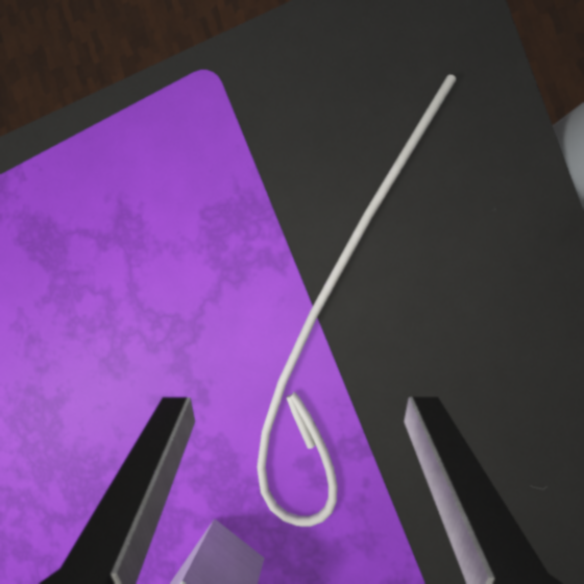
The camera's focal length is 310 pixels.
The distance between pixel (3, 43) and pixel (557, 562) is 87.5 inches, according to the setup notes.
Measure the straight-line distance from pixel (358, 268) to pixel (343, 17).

It comes to 7.6 inches.

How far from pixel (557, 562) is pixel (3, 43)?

Straight line: 87.5 inches.

